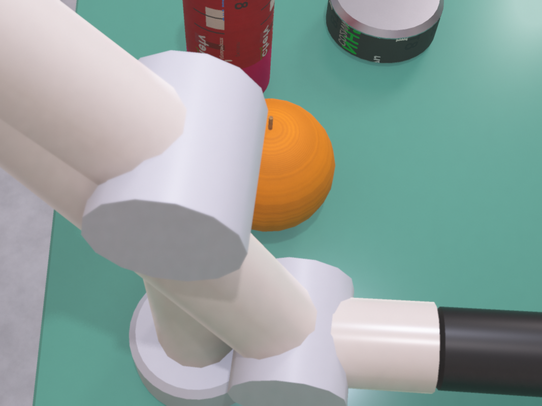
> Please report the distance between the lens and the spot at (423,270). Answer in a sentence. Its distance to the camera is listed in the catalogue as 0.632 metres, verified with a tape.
You said it's 0.632 metres.
